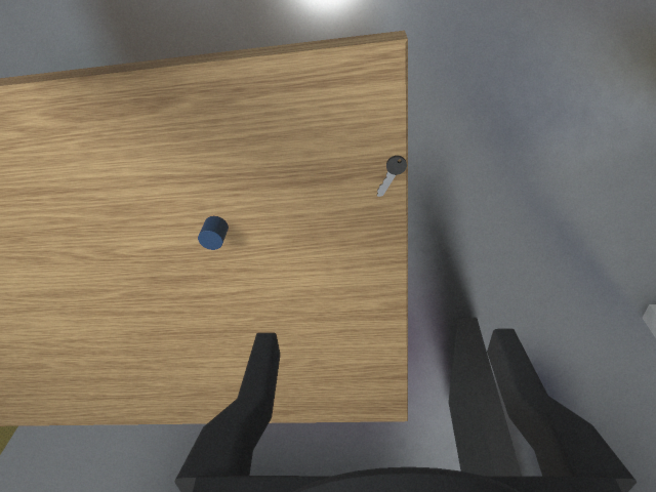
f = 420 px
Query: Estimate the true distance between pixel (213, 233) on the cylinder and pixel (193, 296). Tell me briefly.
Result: Approximately 0.136 m.
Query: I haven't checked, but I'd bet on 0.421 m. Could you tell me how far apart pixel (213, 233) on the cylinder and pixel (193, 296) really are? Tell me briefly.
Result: Around 0.136 m, point to point.
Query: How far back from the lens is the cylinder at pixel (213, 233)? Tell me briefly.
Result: Looks like 0.419 m.
